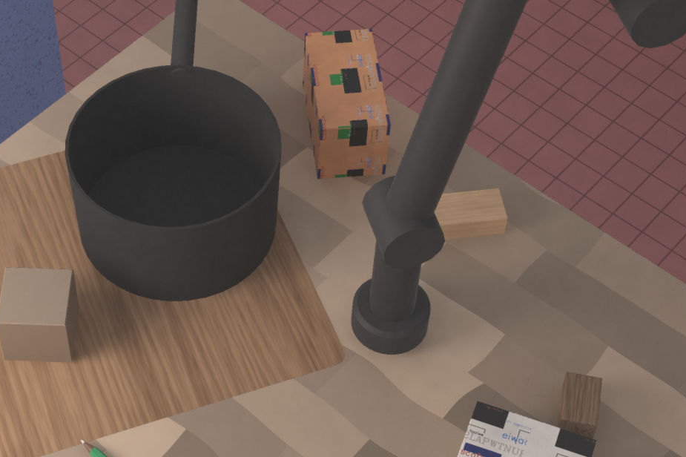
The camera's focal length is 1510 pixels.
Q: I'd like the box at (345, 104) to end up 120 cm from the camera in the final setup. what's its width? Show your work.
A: Depth ≈ 149.7 cm
Opposite edges: (307, 109), (385, 97)
Size in the image = √((385 - 307)² + (109 - 97)²) = 79 px
Real size = depth × size in the image / focal length = 149.7 × 79 / 1510 = 7.8 cm
